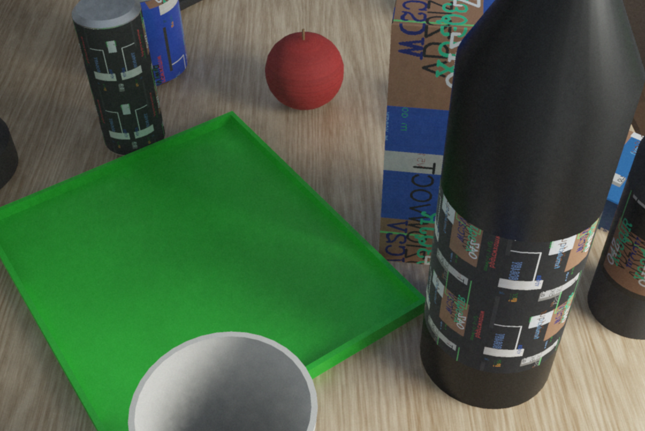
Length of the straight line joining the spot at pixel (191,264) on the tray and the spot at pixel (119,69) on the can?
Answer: About 0.165 m
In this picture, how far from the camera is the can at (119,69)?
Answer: About 0.628 m
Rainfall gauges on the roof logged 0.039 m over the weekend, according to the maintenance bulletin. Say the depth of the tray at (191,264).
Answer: About 0.601 m
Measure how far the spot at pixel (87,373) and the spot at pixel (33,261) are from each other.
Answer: About 0.118 m
